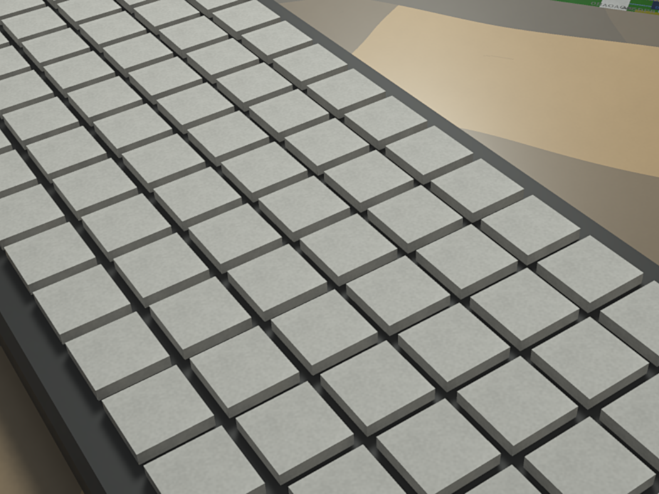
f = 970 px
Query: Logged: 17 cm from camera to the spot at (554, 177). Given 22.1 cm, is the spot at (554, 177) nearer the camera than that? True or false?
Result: true
